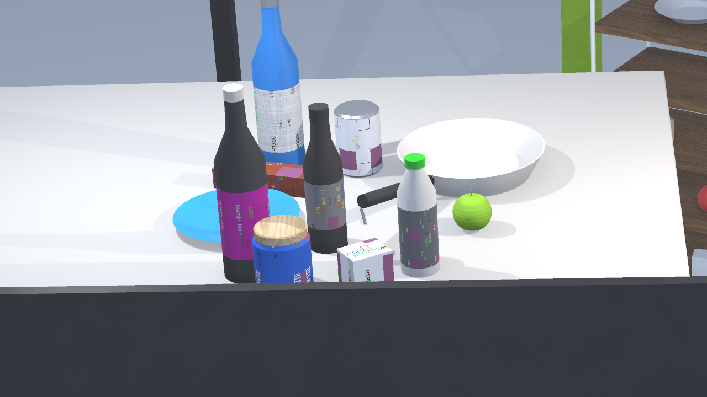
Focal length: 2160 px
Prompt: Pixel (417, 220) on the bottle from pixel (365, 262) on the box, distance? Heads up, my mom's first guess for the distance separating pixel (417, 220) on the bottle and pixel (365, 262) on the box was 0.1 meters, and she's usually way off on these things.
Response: 0.11 meters or so.

